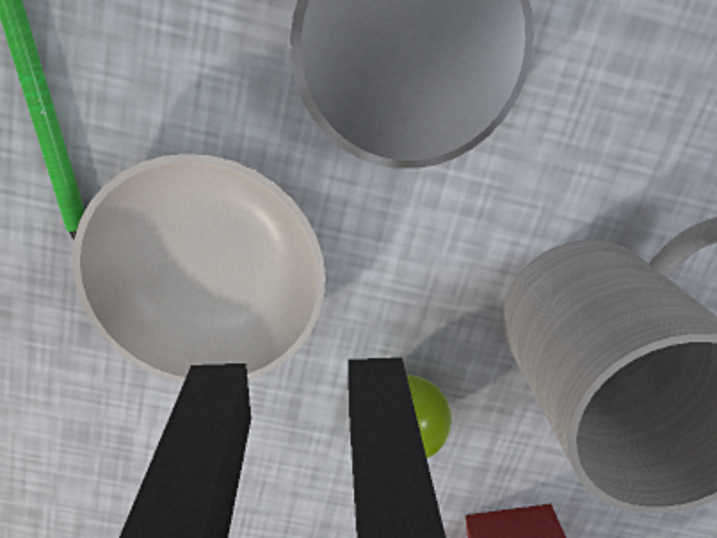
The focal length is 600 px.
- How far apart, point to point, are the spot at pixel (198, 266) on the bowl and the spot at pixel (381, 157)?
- Going straight from the spot at pixel (198, 266) on the bowl to the spot at pixel (381, 157) covers 101 millimeters.
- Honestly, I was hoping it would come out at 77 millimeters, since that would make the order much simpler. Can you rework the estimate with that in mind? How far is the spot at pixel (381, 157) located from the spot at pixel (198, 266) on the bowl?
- The segment joining the spot at pixel (198, 266) on the bowl and the spot at pixel (381, 157) has a length of 101 millimeters.
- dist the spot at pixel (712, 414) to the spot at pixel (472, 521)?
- The Euclidean distance from the spot at pixel (712, 414) to the spot at pixel (472, 521) measures 143 millimeters.
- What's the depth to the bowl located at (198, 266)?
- The depth of the bowl located at (198, 266) is 266 millimeters.
